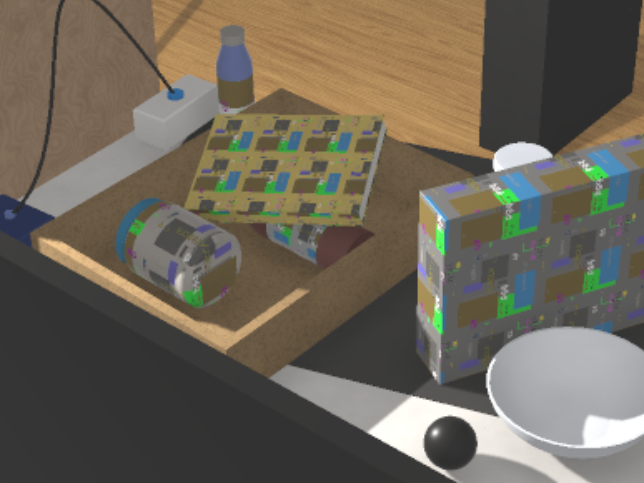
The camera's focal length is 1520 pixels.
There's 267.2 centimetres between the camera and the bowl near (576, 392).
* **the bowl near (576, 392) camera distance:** 267.2 centimetres
